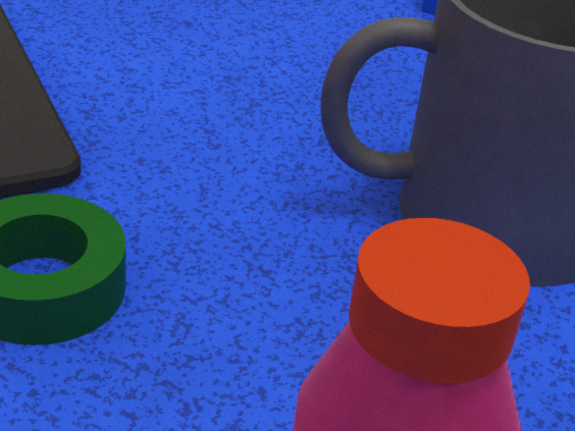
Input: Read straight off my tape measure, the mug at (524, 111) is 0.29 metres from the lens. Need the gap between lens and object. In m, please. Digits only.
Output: 0.29
